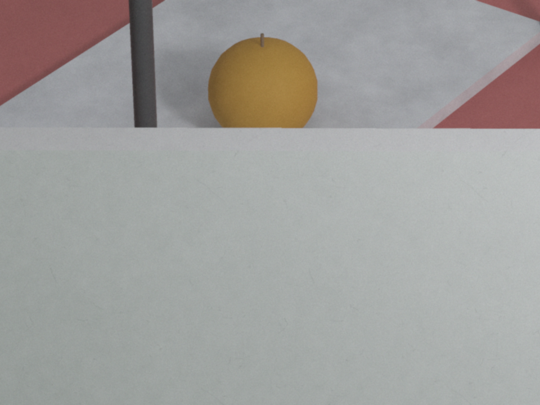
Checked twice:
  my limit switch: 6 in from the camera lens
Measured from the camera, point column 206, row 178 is 46 in away.
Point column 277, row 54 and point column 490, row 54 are 9 in apart.
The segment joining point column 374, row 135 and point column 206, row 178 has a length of 3 in.
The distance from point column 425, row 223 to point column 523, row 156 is 2 in.
